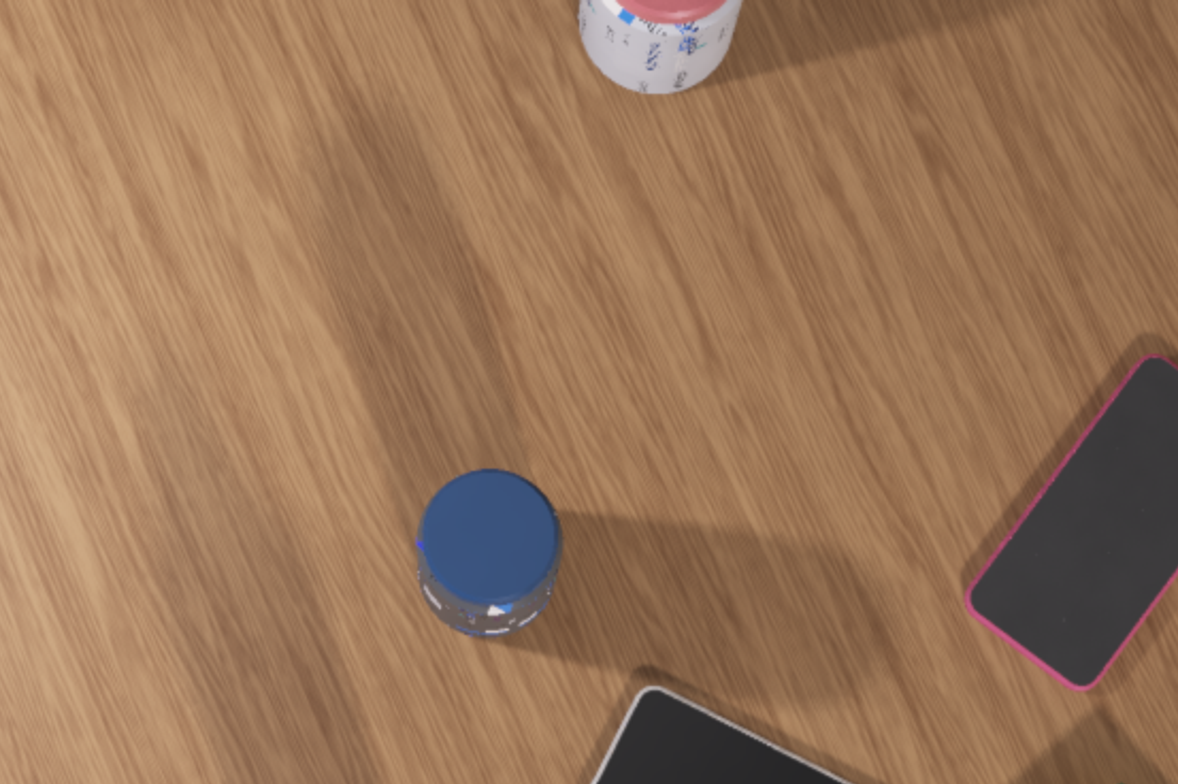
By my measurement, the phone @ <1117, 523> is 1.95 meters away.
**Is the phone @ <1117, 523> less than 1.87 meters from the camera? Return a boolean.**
False

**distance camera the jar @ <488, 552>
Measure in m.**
1.81 meters

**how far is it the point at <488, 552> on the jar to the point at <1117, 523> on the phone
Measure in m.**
0.36 meters

